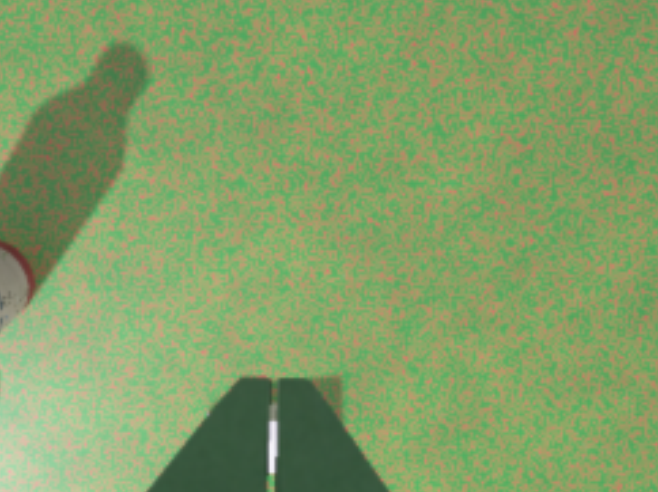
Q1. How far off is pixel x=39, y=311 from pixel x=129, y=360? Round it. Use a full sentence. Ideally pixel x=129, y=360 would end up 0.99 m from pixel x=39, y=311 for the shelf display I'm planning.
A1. A straight line from pixel x=129, y=360 to pixel x=39, y=311 would be 0.08 m long.

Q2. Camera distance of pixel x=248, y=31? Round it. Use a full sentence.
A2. The distance between the lens and pixel x=248, y=31 is 0.46 m.

